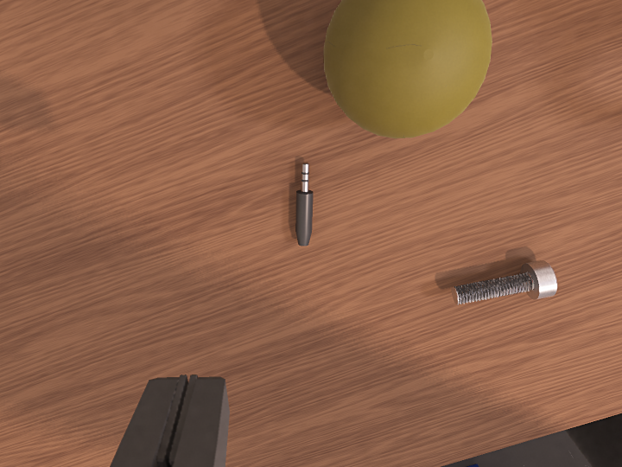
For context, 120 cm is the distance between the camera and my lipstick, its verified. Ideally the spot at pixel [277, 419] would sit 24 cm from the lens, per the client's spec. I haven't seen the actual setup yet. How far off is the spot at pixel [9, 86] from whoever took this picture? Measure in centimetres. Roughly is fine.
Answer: About 18 cm from the camera.
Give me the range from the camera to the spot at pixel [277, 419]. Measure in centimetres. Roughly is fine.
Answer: It's about 26 cm away.
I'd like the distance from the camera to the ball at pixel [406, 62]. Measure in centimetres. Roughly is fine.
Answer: Estimated at 13 cm.
